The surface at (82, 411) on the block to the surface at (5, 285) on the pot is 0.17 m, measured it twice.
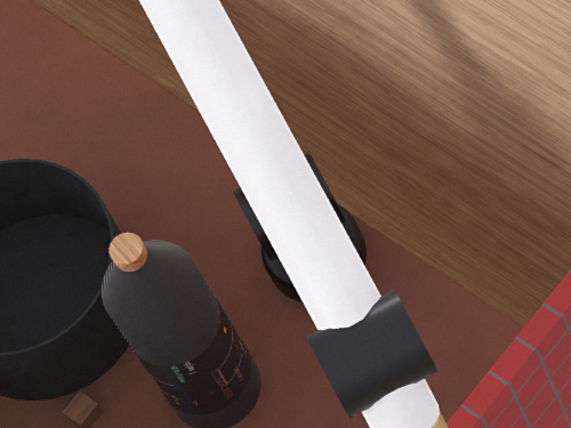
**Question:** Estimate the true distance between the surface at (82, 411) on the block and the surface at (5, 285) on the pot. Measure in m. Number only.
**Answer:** 0.17

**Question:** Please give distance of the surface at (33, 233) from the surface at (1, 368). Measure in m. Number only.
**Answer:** 0.19

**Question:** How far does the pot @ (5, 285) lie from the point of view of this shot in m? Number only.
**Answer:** 3.77

